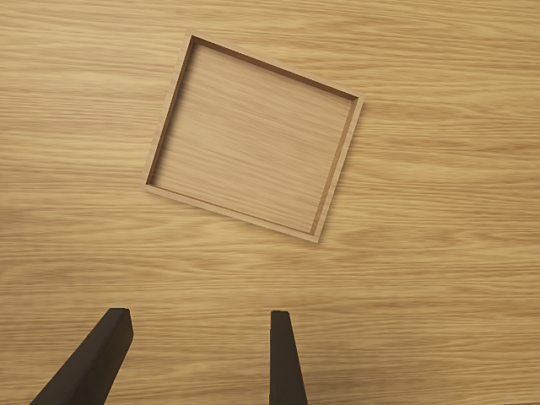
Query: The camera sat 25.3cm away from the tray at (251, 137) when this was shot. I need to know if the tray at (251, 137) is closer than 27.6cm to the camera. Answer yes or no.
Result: Yes
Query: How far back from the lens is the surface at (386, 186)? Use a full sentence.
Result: The camera is separated from the surface at (386, 186) by 27.1cm.
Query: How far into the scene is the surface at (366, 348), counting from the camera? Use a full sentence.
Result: The distance from the camera to the surface at (366, 348) is 27.9cm.
